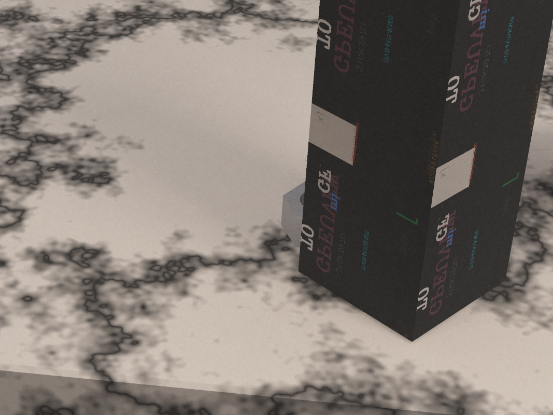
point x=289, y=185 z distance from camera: 27.8 inches
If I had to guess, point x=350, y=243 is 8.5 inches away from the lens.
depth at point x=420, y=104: 21.7 inches
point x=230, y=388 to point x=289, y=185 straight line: 6.1 inches
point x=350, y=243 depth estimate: 24.1 inches
